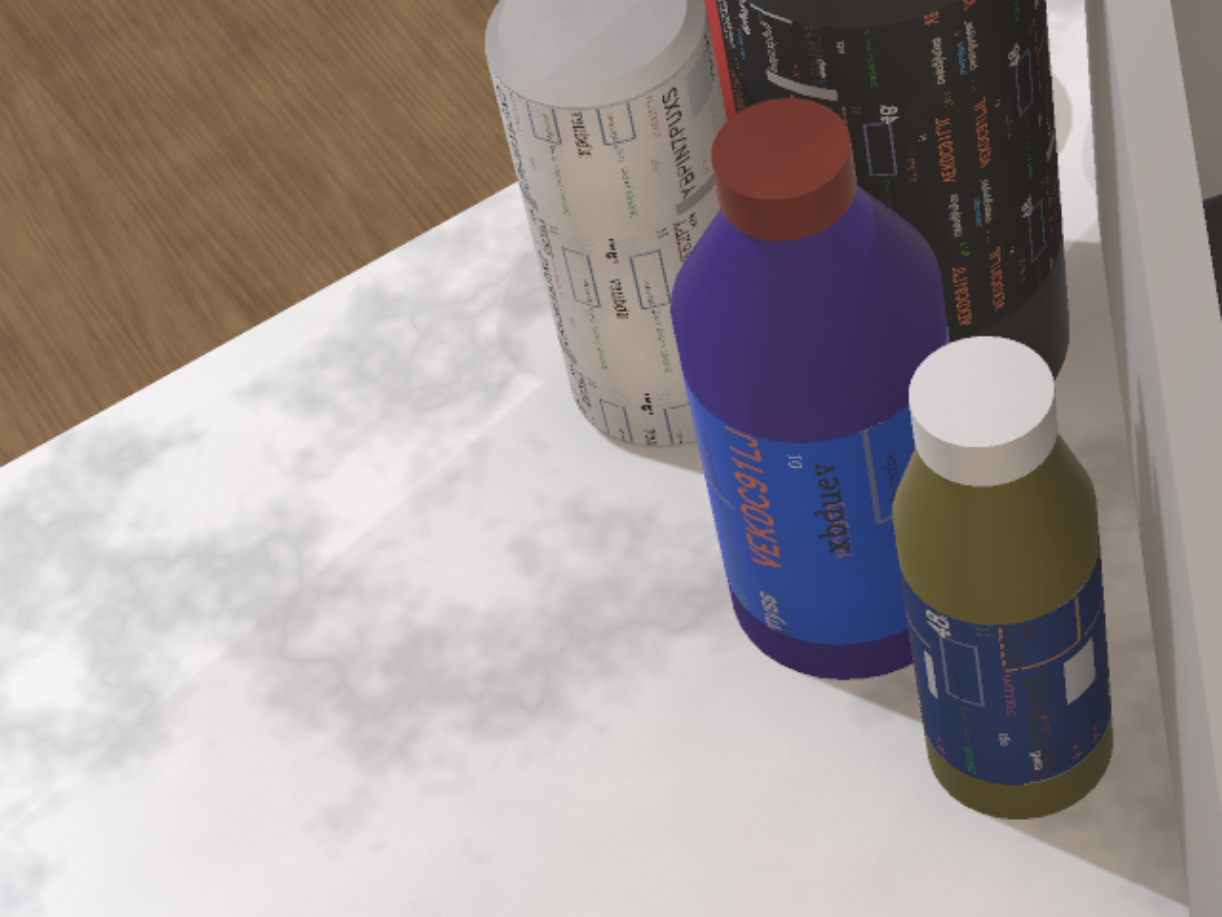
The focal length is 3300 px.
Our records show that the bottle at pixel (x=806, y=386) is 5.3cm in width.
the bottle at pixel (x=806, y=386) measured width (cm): 5.3
